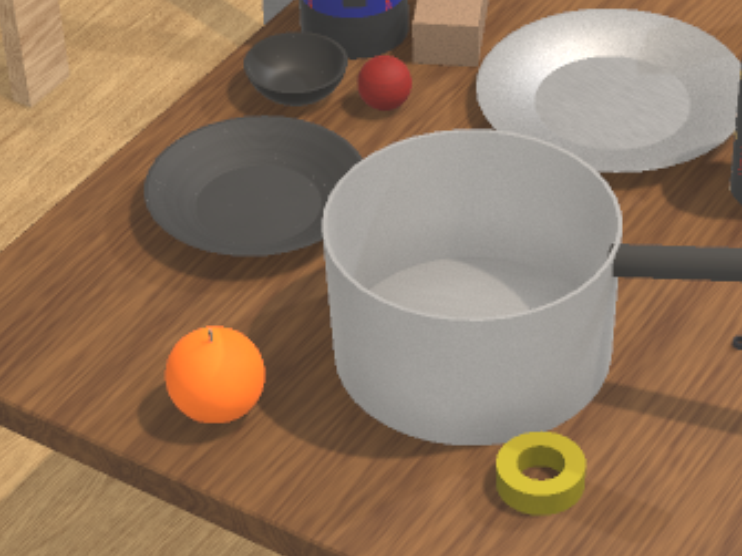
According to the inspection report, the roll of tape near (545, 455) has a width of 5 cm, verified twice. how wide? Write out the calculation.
True span = 5.0 cm (from the question)
There's nothing to calculate: the width is 5.0 cm.
